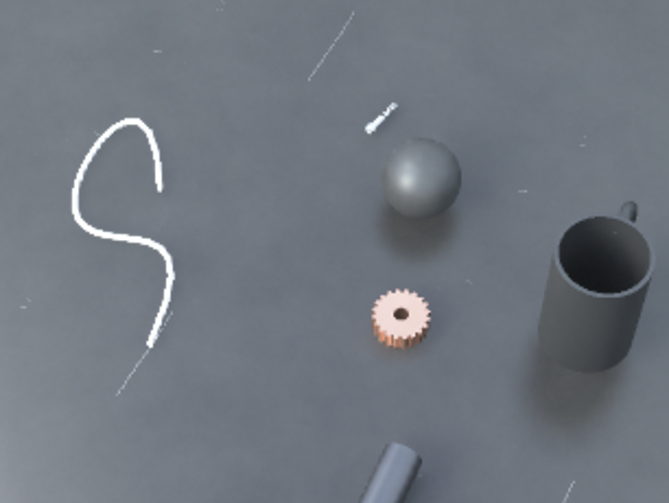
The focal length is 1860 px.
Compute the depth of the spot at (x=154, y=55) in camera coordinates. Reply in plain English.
The camera is separated from the spot at (x=154, y=55) by 141 centimetres.
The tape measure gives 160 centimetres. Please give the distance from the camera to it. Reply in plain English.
Along the camera's viewing axis, the spot at (x=154, y=55) is 160 centimetres out.
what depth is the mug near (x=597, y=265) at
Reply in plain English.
Along the camera's viewing axis, the mug near (x=597, y=265) is 144 centimetres out.
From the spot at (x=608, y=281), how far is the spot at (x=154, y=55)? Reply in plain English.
Between the spot at (x=608, y=281) and the spot at (x=154, y=55), the distance is 44 centimetres.
